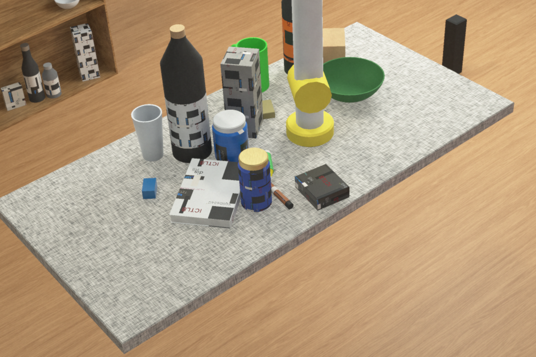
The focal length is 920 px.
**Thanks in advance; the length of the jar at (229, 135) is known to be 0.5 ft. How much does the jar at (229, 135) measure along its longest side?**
0.5 ft

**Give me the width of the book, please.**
0.6 ft

